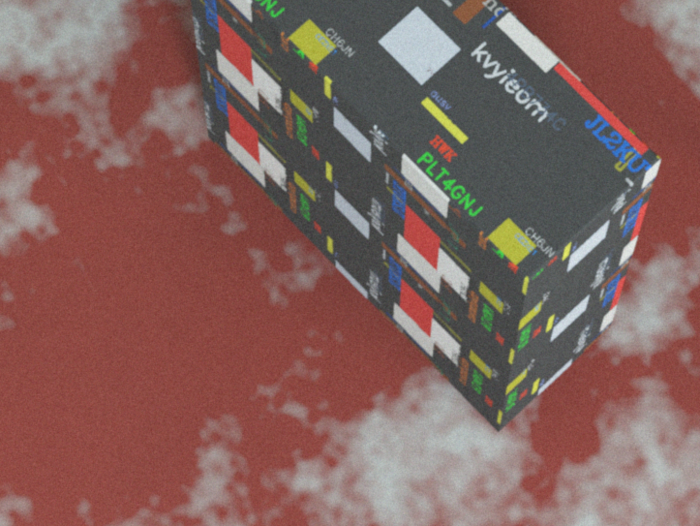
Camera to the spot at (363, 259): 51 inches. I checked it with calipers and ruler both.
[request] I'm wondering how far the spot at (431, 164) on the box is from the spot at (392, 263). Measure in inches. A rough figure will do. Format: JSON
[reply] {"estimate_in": 5}
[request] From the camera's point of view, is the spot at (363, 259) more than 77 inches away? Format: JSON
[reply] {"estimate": false}
